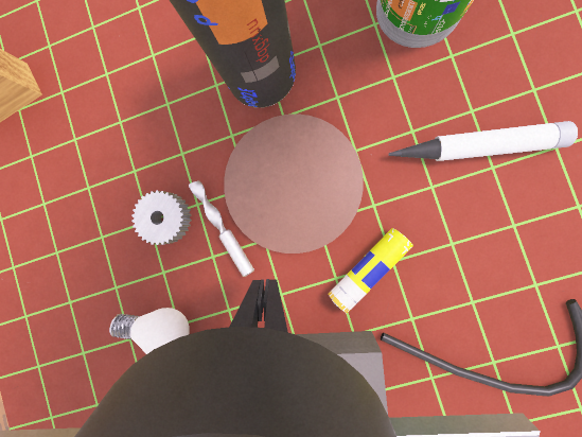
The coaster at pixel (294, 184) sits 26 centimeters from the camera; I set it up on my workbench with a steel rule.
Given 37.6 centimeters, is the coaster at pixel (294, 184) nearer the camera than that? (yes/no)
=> yes
